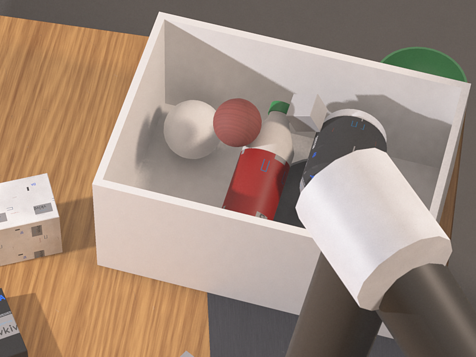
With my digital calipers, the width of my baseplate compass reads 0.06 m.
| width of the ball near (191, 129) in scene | 0.06 m |
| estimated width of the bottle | 0.06 m |
